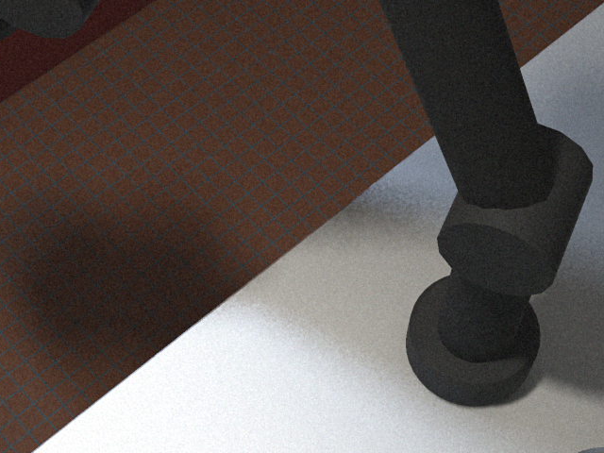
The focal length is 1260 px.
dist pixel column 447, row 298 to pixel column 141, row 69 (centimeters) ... 118.2
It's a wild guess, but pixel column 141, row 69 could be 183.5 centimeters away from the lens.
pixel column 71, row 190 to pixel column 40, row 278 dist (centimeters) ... 14.7
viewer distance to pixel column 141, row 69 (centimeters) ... 192.4
